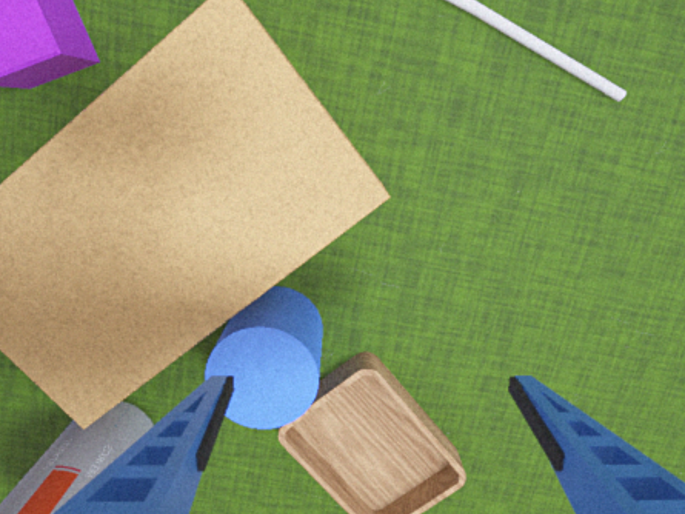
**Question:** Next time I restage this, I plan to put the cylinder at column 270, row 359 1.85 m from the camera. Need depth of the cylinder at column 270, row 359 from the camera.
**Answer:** 0.246 m

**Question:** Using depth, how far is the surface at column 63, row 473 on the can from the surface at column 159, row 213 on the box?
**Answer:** 0.139 m

